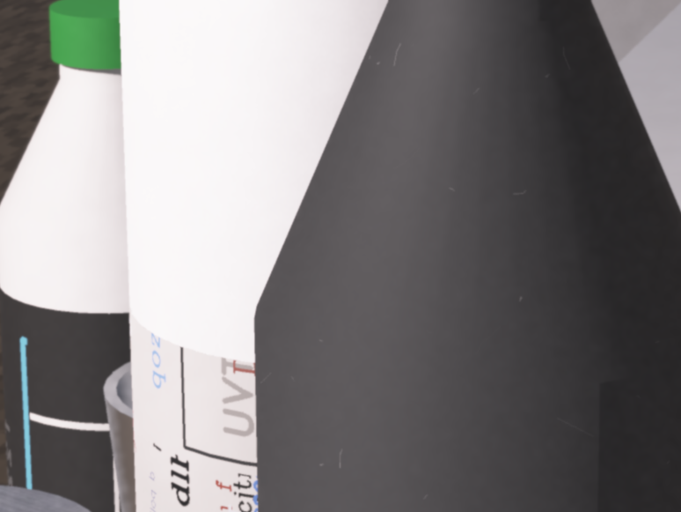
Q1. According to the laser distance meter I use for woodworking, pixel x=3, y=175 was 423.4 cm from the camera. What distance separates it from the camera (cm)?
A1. 423.4 cm.

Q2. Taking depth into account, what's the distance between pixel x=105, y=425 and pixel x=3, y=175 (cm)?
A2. 351.9 cm.

